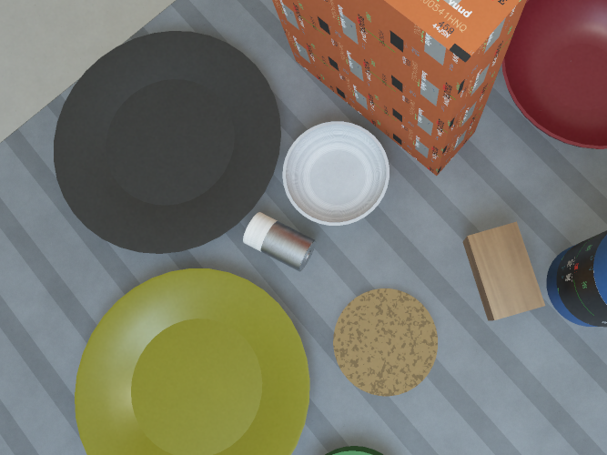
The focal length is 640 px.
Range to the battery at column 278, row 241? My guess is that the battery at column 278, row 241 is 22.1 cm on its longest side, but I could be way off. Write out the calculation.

Real span ~ 6.4 cm
Endpoints: (249, 226), (309, 257)
Span in pixels = sqrt((309 - 249)**2 + (257 - 226)**2) = 68 px
Distance = focal length * real span / span in pixels = 640 * 6.4 / 68 = 60.2 cm
